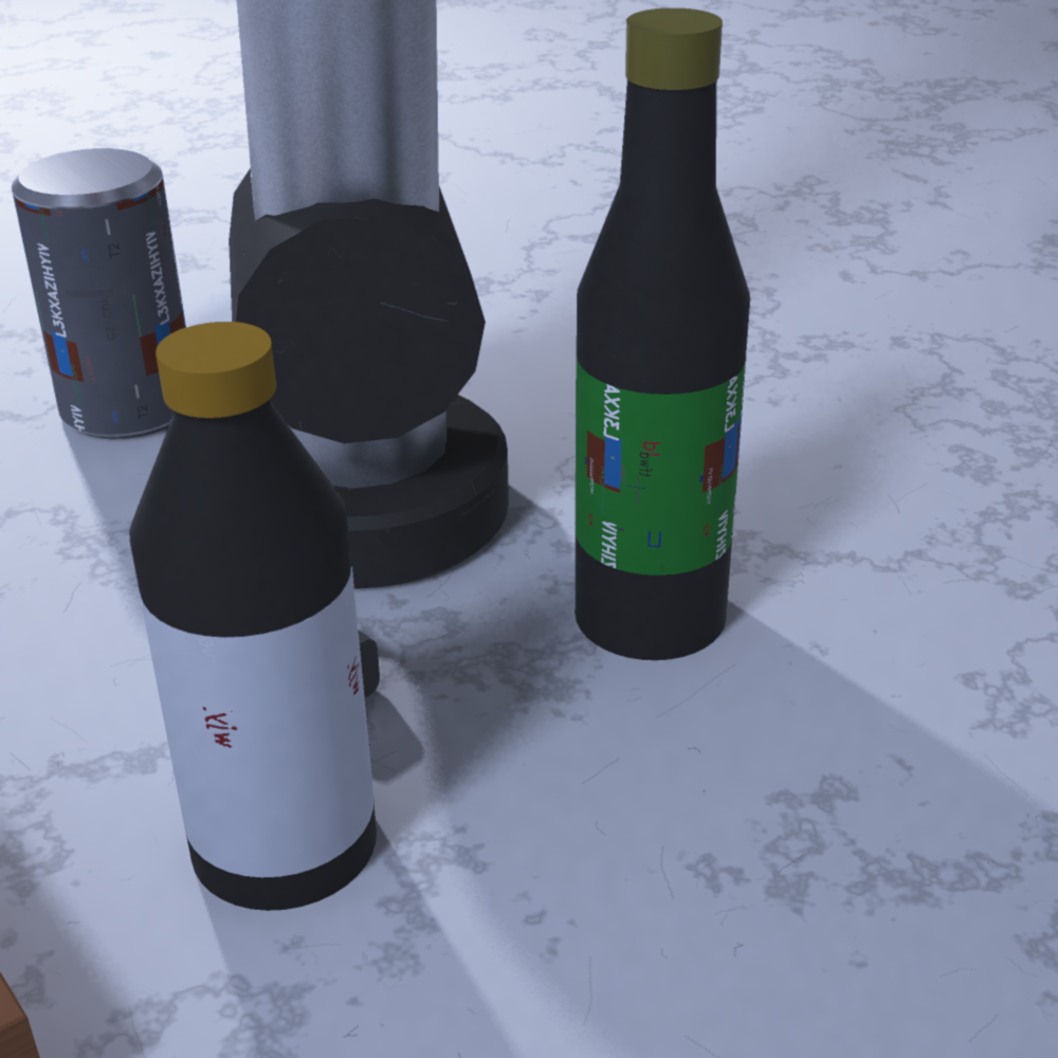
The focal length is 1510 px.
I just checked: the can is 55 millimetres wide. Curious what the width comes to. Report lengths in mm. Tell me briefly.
That's given as 55 millimetres.
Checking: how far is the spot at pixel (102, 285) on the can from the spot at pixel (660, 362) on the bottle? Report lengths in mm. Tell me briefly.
It comes to 248 millimetres.
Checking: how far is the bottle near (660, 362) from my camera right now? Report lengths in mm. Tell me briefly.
It's 430 millimetres away.
